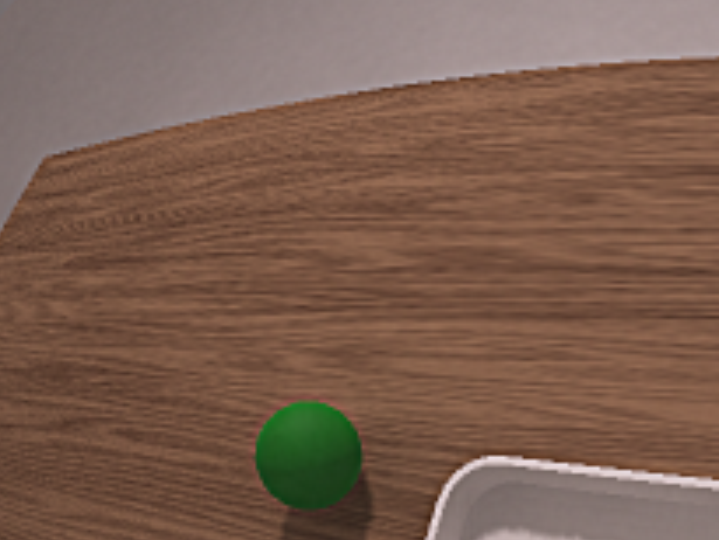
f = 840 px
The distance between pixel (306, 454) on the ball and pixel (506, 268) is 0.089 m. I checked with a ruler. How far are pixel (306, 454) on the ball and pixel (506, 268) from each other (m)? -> 0.089 m
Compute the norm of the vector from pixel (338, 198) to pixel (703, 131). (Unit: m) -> Approximately 0.142 m
